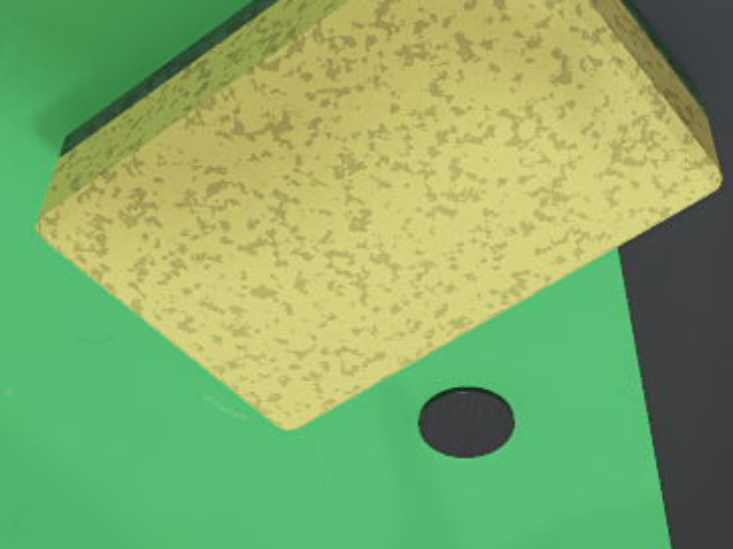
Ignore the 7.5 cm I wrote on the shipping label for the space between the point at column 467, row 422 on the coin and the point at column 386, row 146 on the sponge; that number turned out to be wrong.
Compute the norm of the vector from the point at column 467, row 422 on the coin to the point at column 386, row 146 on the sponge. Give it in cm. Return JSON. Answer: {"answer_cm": 9.4}
